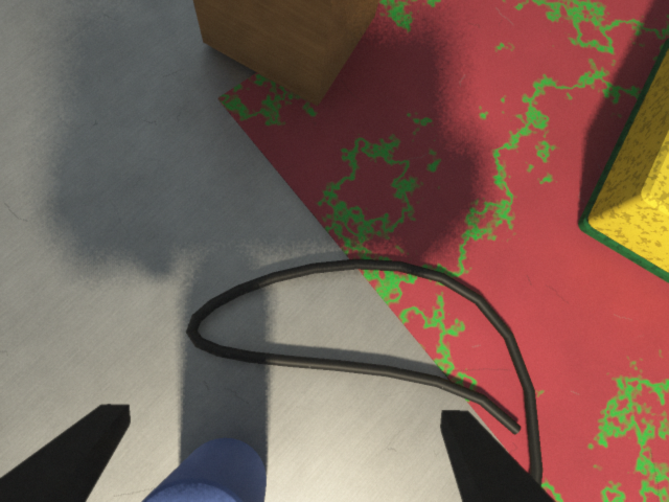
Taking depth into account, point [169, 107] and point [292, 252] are 7.8 centimeters apart.
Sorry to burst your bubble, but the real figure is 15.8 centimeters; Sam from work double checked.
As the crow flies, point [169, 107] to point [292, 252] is 15.8 centimeters.
